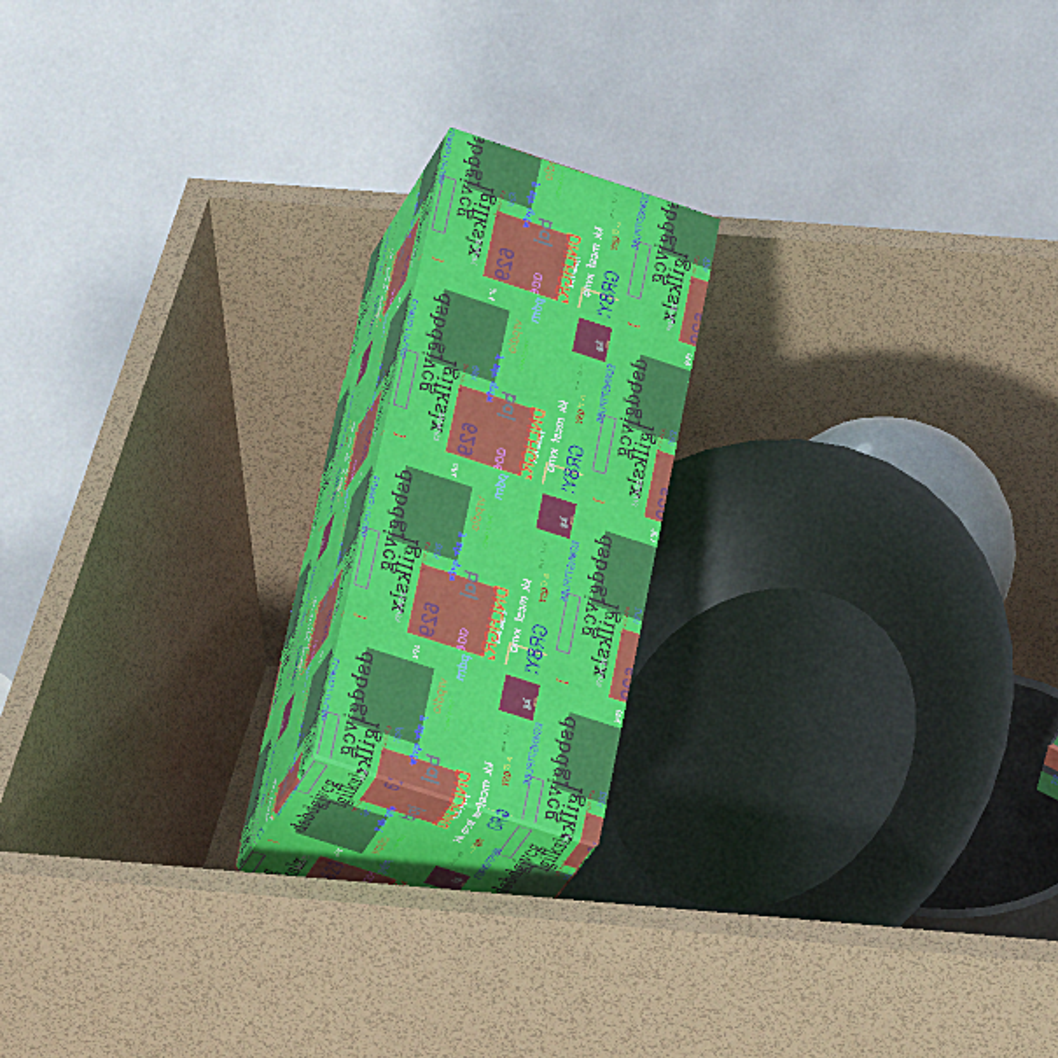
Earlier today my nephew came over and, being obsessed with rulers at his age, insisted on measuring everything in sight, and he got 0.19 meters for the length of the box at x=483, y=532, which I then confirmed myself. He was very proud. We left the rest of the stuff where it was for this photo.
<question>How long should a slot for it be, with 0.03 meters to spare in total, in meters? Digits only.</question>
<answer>0.22</answer>
